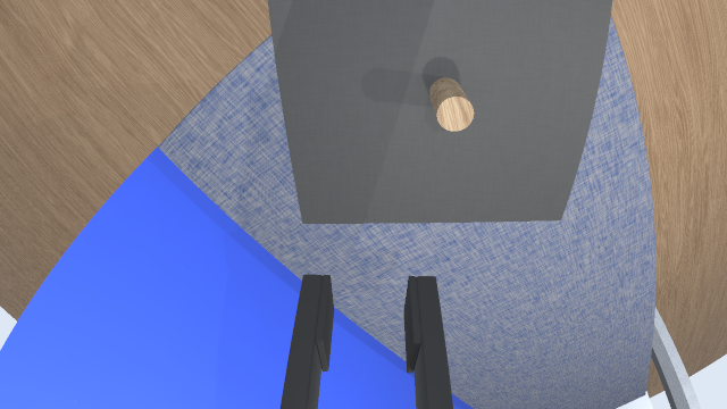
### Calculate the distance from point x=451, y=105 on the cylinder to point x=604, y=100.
~8.8 in

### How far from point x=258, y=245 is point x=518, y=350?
~24.8 in

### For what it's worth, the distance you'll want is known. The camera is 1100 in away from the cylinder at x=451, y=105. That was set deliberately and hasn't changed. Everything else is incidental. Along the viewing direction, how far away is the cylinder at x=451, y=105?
I think there's been a mix-up: it looks like 12.5 in, not 1100 in.

